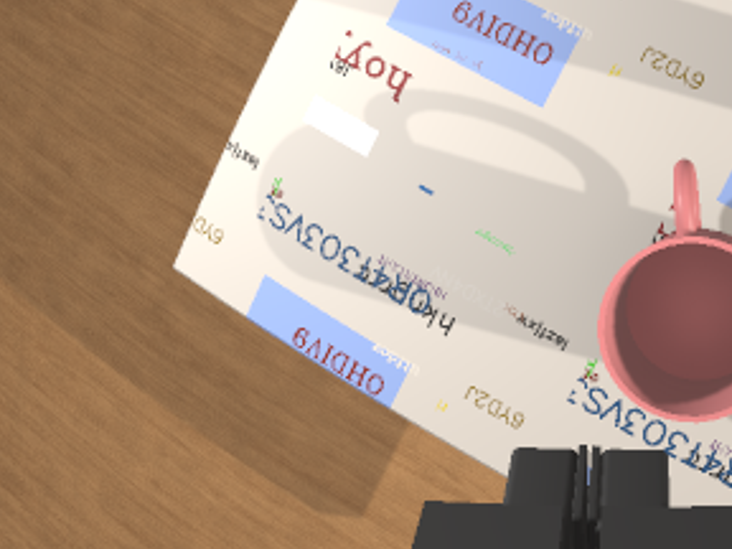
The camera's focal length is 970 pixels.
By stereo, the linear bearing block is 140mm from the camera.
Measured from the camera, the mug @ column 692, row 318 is 504mm away.
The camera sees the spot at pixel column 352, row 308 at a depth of 582mm.
